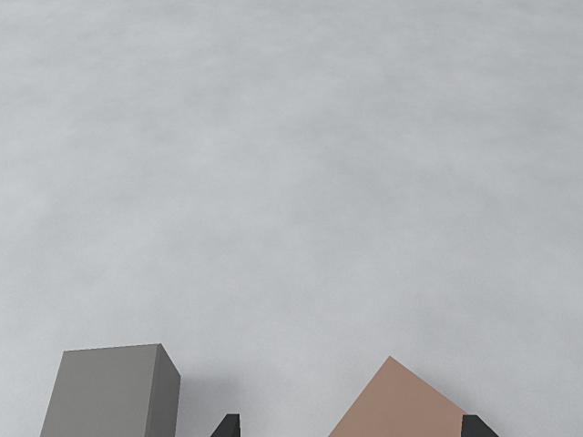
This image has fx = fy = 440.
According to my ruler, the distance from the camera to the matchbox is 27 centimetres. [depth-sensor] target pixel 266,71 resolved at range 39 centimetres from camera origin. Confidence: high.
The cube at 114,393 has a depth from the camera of 17.5 centimetres.
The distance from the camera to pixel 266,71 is 39 centimetres.
